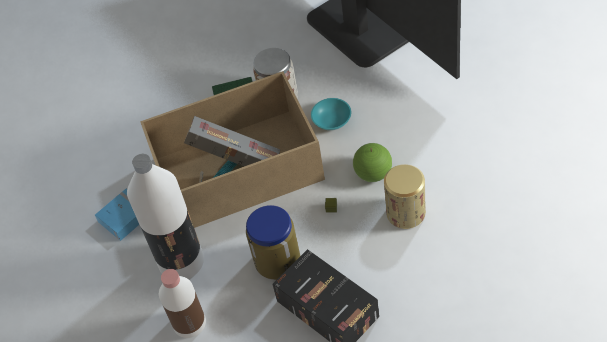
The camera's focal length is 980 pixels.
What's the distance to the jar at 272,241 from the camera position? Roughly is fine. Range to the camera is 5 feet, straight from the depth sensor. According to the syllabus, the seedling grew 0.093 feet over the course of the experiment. 5 feet.
